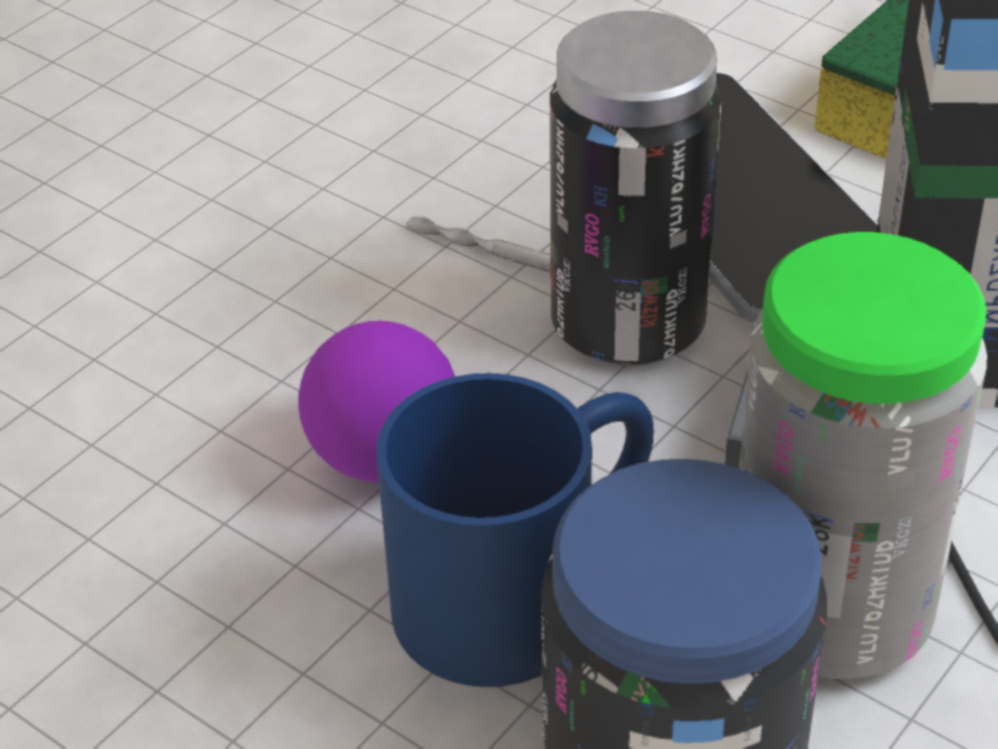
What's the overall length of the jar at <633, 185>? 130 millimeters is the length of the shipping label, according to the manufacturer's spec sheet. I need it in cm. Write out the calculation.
Distance from the camera ≈ 72.2 cm
Edge pixels: (634, 10), (634, 363)
Span in the image = 363 − 10 = 353 px
Focal length ≈ 1920 px
Actual span = distance from the camera × span in the image ÷ focal length = 72.2 × 353 ÷ 1920 = 13.3 cm
